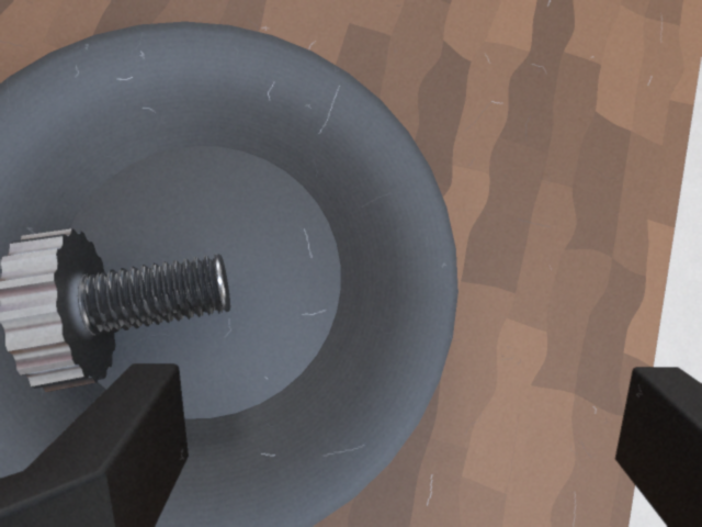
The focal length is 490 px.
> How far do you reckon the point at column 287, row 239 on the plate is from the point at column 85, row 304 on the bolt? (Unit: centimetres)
Roughly 6cm.
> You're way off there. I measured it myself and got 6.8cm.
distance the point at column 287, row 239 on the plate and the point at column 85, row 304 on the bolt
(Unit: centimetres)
6.8cm.
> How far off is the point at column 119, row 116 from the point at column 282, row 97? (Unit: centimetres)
Roughly 5.6cm.
